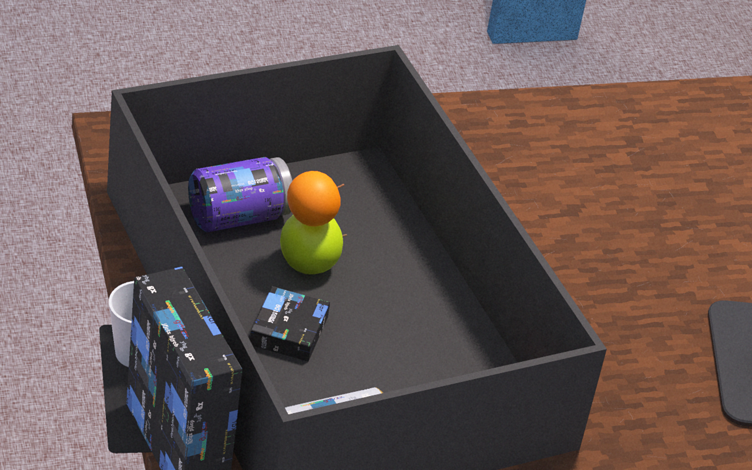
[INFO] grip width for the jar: 0.08 m
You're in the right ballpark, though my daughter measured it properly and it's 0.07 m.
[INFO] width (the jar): 0.07 m
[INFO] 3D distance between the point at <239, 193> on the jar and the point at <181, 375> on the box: 0.4 m
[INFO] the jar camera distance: 2.33 m
